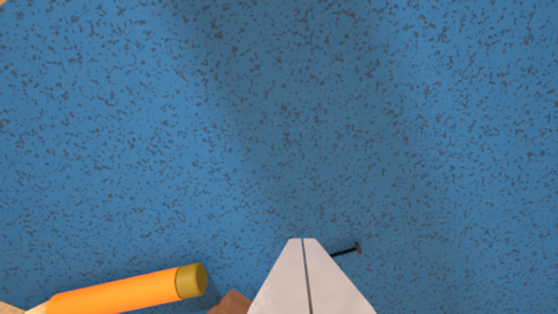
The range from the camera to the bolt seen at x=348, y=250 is 16.3 centimetres.
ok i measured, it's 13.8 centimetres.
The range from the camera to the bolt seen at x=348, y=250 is 13.8 centimetres.
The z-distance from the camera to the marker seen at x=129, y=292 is 13.5 centimetres.
